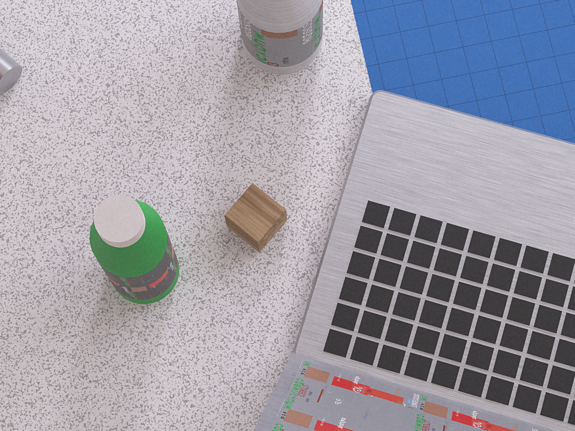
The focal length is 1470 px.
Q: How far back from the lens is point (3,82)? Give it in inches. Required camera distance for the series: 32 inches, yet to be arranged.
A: 41.4
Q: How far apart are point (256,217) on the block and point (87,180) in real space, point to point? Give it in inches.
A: 5.1
